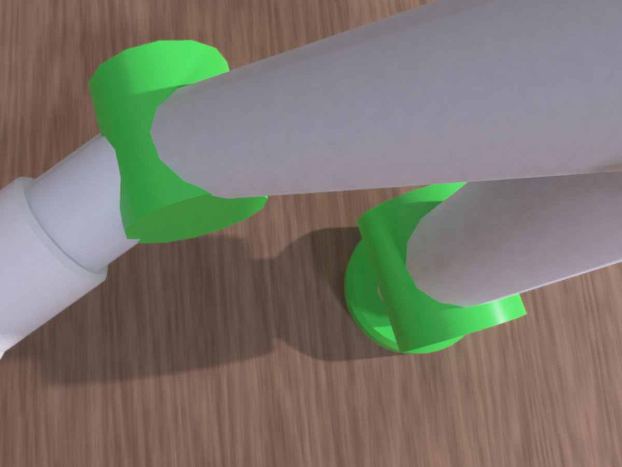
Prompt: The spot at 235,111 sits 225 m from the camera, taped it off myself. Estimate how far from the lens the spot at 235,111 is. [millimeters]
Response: Roughly 225 mm. The 225 m figure must have the wrong number or unit.

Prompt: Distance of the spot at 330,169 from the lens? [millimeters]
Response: 204 mm.

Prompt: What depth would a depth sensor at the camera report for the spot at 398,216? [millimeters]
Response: 319 mm.

